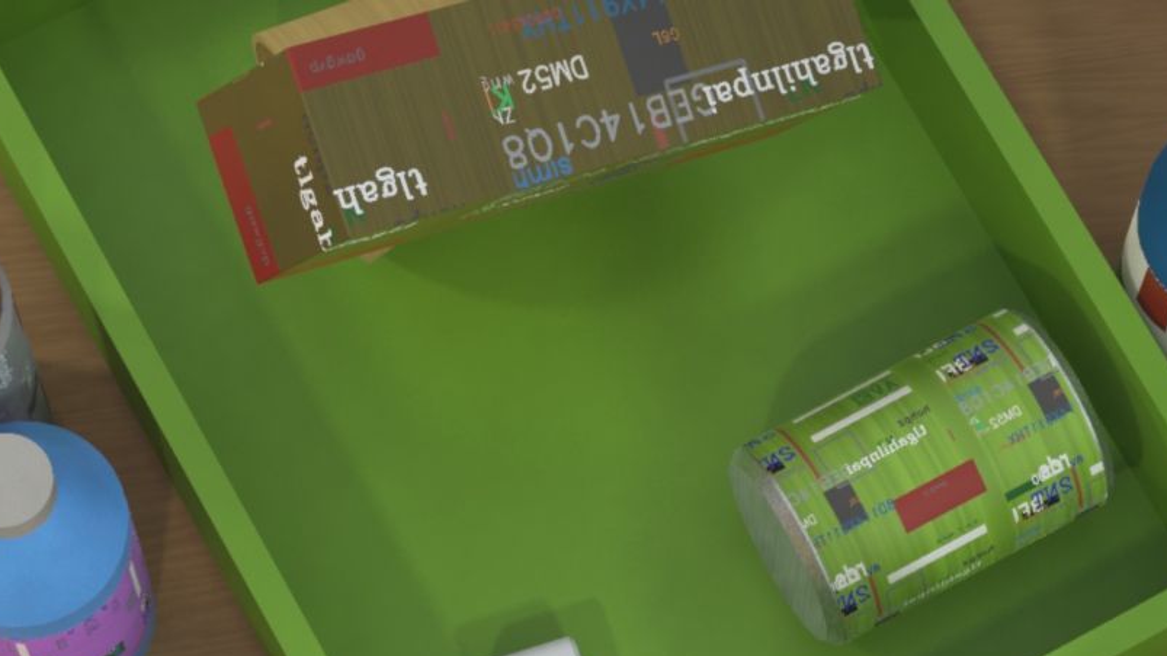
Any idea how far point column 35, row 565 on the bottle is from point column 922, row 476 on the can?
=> about 0.29 m
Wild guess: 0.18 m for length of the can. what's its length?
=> about 0.12 m
